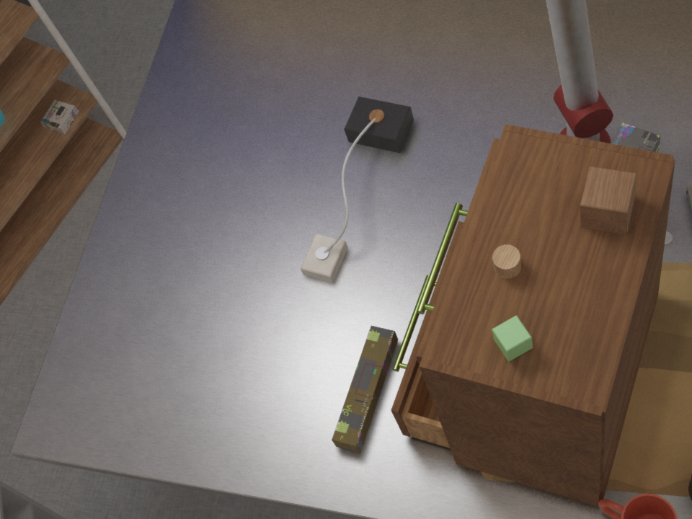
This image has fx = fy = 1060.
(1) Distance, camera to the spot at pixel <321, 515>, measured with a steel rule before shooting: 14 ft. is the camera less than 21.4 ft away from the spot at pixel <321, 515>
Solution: yes
